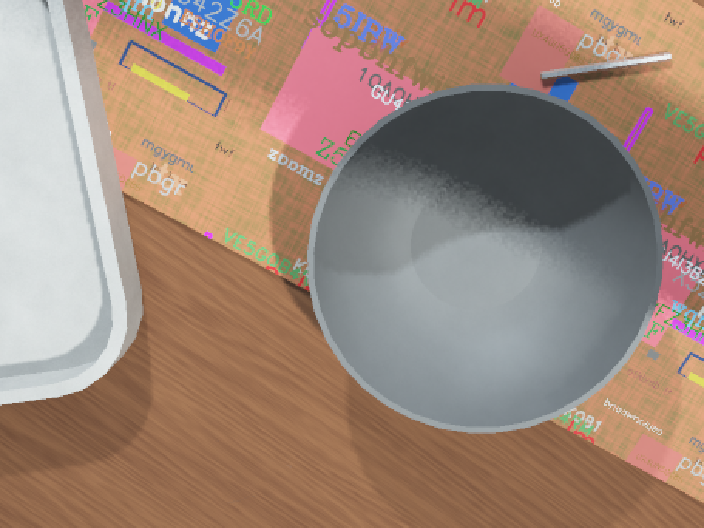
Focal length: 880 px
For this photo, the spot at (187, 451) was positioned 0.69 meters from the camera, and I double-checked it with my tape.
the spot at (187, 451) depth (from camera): 0.69 meters
